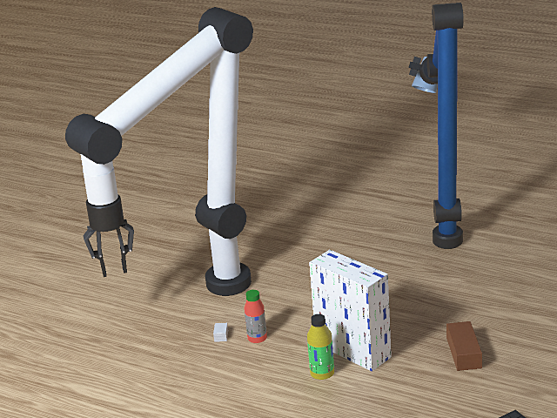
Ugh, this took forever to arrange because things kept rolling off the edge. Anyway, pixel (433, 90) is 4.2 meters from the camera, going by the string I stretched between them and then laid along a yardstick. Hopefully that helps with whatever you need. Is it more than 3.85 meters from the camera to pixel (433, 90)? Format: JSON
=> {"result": true}
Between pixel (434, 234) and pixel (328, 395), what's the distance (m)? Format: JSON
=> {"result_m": 0.88}
